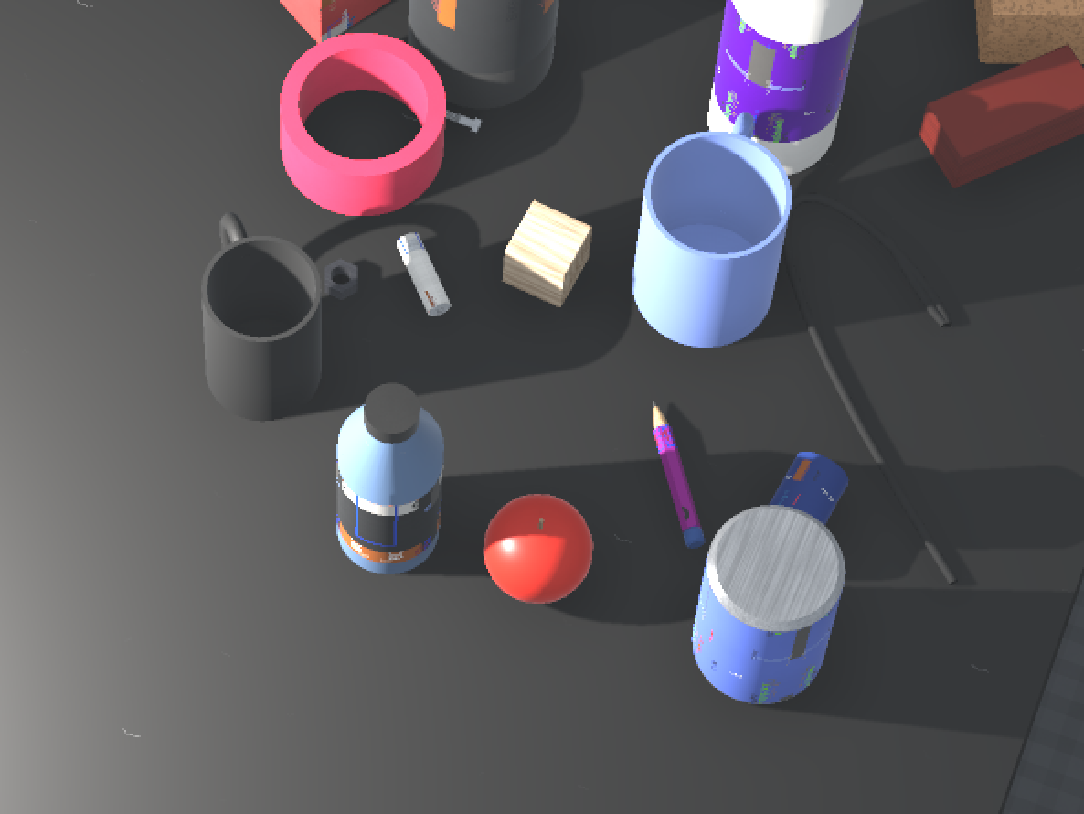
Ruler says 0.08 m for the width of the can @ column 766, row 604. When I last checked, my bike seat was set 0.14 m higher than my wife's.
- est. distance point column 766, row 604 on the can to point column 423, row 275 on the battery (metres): 0.35
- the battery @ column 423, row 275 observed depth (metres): 2.65
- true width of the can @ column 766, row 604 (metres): 0.08
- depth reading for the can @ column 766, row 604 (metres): 2.43
